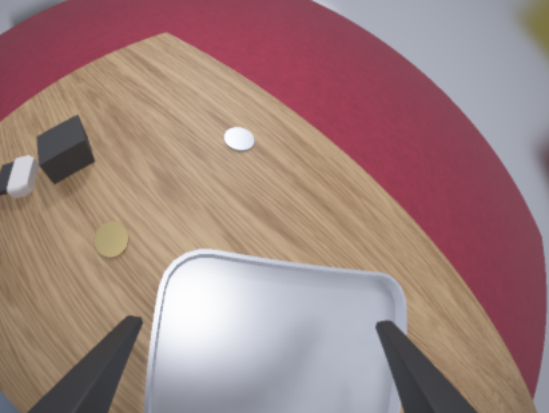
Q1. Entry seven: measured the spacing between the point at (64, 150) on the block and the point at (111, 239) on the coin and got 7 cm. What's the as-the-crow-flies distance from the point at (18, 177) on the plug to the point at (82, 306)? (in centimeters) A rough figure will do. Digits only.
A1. 11

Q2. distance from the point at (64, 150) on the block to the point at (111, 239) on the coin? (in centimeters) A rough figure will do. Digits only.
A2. 7

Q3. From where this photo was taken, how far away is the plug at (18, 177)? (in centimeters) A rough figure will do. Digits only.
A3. 10

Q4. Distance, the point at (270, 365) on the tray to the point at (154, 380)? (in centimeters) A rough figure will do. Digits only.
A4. 7

